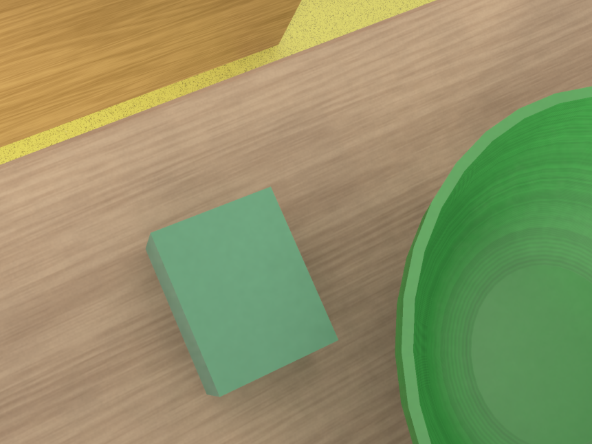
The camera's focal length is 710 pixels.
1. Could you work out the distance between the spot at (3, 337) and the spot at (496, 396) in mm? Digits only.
148
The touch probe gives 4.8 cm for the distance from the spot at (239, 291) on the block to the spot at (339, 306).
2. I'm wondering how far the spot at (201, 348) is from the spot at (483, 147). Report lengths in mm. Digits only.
99
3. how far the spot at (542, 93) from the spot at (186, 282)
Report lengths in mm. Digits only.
166
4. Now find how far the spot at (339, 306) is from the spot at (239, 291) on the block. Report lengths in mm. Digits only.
48
